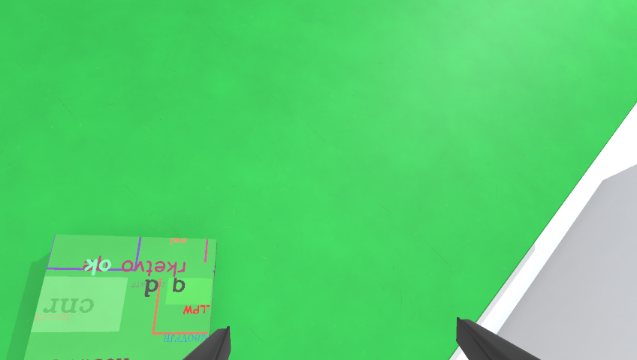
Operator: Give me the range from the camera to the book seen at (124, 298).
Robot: approximately 13.5 inches
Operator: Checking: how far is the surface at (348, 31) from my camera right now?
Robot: approximately 21.1 inches
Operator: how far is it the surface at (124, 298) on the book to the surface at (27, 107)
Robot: approximately 9 inches
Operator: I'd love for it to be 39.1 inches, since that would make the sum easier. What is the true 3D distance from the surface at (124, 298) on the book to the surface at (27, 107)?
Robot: approximately 9 inches
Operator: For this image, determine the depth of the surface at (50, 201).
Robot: approximately 14.9 inches
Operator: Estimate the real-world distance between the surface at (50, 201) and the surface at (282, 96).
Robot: approximately 10.2 inches
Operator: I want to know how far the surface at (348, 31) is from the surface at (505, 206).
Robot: approximately 11.8 inches
